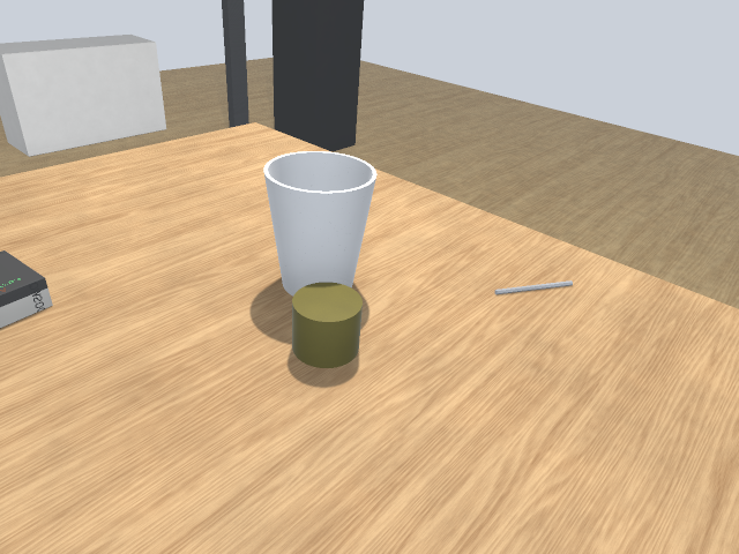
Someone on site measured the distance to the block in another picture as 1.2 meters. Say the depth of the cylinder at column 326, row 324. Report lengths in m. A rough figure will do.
0.35 meters
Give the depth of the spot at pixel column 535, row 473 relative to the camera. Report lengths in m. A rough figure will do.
0.3 meters
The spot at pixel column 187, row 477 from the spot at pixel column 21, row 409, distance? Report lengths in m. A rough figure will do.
0.11 meters
